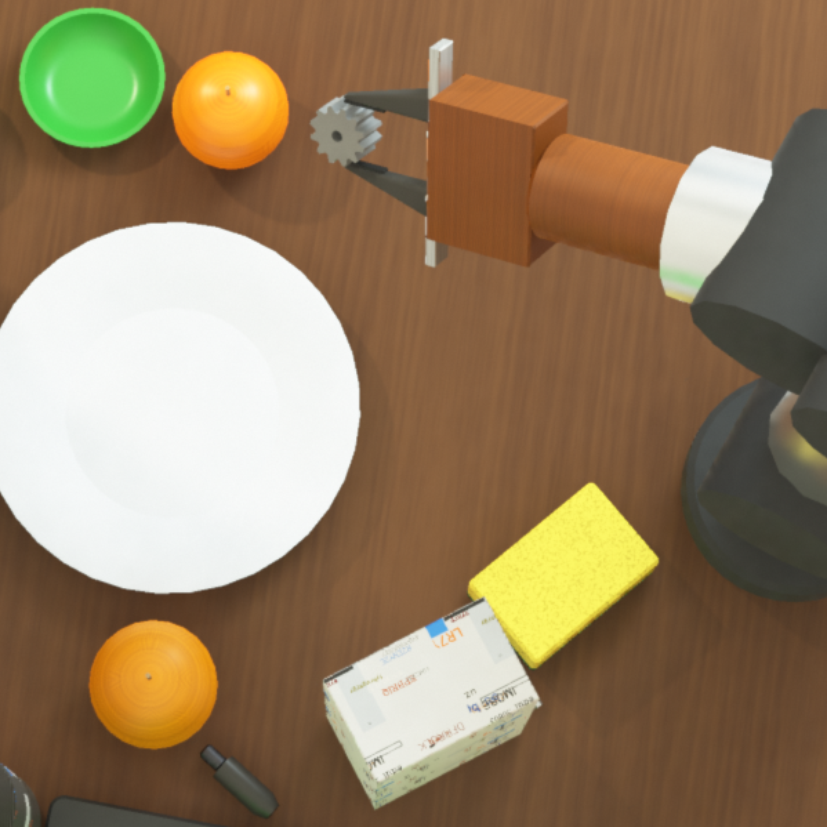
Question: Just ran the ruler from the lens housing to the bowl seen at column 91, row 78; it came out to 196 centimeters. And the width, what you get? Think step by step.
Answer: Distance from the camera = 196.0 cm (as stated)
Opposite edges: (42, 27), (142, 127)
Apparent size = sqrt((142 - 42)^2 + (127 - 27)^2) = 141 px
Focal length ≈ 2900 px
True size = distance from the camera * apparent size / focal length = 196.0 * 141 / 2900 = 9.5 cm
